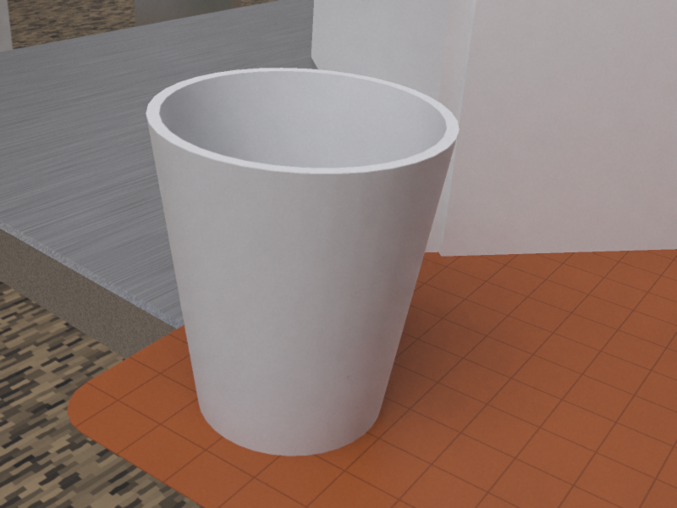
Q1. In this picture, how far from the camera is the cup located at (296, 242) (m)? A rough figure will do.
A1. The cup located at (296, 242) sits about 0.19 metres away.

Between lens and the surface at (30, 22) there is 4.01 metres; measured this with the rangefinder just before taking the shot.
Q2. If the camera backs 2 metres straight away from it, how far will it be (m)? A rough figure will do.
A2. Going by the figure you gave, it's 6.01 metres.

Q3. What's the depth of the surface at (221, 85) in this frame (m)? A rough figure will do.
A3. 0.24 metres.

